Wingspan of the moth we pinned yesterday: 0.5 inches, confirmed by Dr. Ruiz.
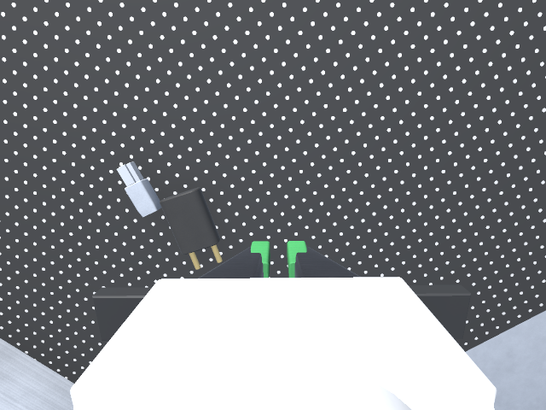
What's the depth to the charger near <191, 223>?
8.3 inches
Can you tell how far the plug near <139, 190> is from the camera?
8.2 inches
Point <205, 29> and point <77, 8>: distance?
3.5 inches
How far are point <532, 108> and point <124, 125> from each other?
12 inches
